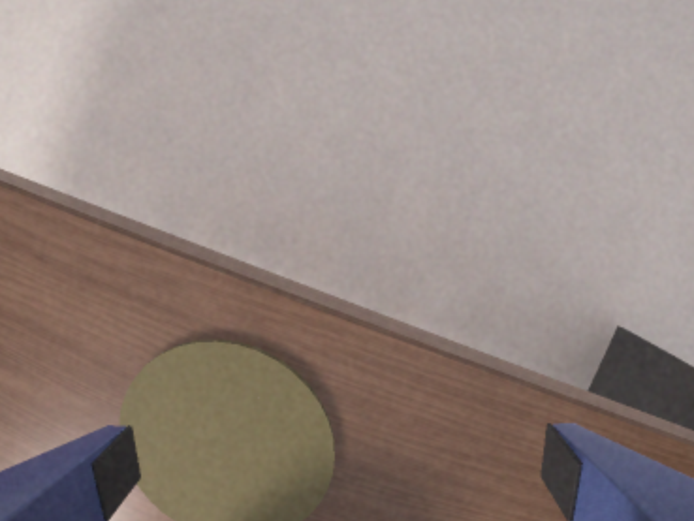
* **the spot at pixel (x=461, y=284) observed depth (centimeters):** 85.9
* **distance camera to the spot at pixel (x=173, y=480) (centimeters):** 21.8
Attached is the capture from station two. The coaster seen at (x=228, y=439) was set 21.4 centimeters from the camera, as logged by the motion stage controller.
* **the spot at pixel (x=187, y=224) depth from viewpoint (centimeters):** 85.8
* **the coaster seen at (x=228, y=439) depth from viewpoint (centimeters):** 21.4
